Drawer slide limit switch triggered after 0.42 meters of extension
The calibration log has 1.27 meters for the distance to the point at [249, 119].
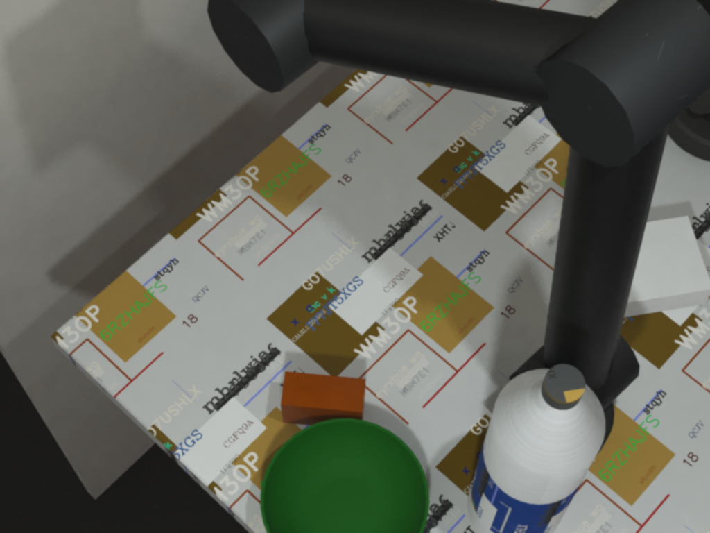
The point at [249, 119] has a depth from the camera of 1.27 meters.
